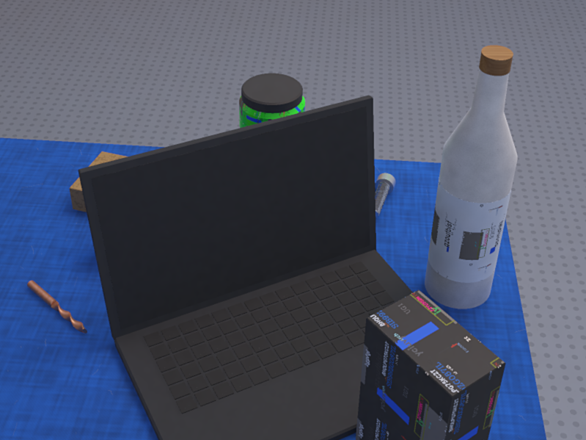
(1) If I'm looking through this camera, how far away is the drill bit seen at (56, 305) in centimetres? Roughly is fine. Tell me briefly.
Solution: Roughly 94 centimetres.
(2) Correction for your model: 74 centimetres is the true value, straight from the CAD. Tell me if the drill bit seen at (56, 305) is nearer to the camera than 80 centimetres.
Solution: yes
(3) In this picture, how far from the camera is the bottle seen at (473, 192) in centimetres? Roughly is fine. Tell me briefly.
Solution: The depth is 69 centimetres.
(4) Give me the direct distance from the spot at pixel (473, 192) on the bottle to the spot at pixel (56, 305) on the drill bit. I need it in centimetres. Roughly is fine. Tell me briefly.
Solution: Straight line: 37 centimetres.
